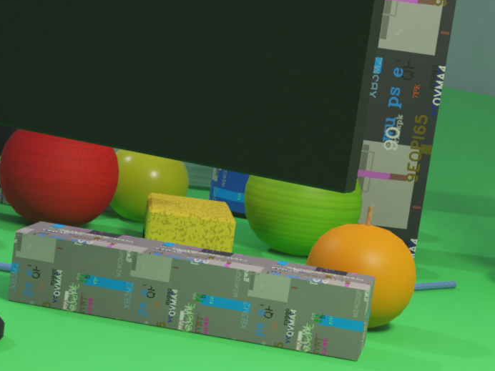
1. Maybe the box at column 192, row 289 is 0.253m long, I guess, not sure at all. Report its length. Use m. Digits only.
0.182
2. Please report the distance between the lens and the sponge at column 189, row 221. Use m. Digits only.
0.964
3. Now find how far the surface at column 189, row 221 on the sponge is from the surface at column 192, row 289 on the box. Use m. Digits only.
0.216
